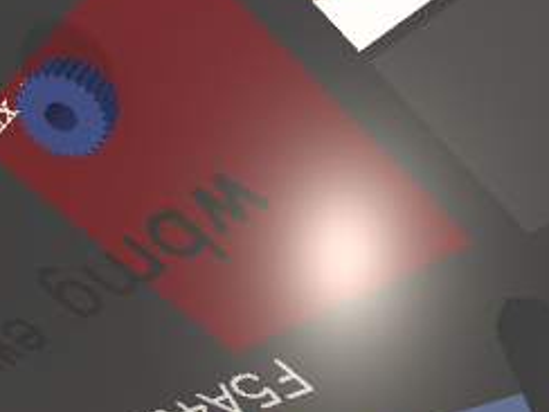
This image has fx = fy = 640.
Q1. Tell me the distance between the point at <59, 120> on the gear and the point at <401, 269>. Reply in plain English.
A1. About 10.1 cm, straight-line.

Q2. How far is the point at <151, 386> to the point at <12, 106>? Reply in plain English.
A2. I get 12.2 cm.

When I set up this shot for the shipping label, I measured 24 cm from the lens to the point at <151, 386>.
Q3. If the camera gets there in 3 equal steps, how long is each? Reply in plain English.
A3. Going by the figure you gave, it's 8 cm.

